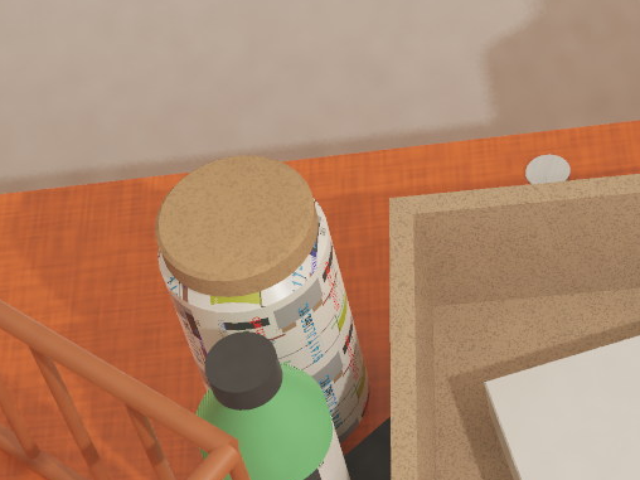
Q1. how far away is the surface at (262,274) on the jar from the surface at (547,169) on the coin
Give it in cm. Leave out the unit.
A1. 24.4

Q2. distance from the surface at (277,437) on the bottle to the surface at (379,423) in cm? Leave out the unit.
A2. 13.3

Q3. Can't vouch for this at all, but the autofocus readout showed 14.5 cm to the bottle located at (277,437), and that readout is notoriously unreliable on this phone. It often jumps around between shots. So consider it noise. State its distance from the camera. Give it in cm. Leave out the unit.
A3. 77.9

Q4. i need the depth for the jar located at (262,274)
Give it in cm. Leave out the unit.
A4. 79

